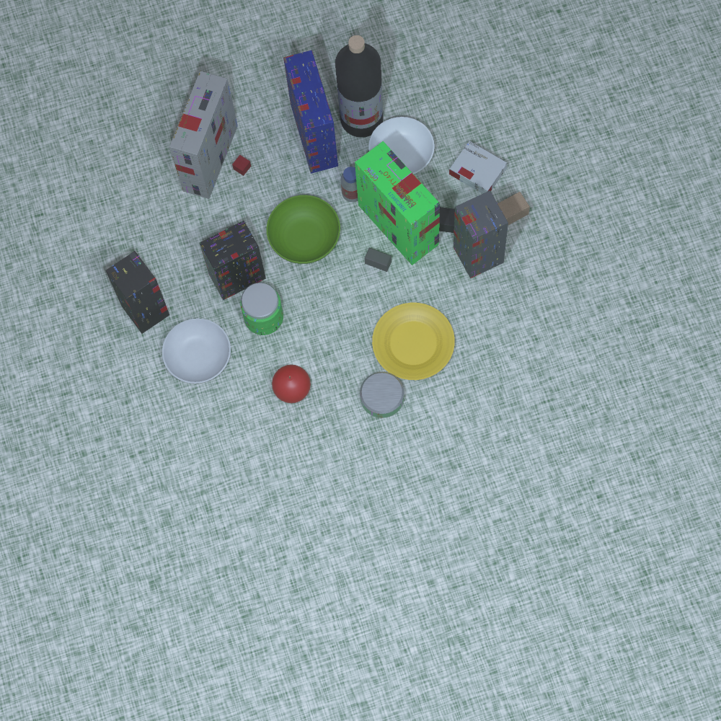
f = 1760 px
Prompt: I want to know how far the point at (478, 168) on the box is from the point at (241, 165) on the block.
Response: 0.47 m

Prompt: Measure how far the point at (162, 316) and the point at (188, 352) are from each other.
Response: 0.09 m

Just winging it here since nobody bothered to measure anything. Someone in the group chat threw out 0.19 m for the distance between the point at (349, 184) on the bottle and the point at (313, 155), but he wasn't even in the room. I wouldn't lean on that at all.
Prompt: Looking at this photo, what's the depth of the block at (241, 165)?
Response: 3.55 m

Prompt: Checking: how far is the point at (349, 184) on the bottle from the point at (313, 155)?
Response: 0.09 m

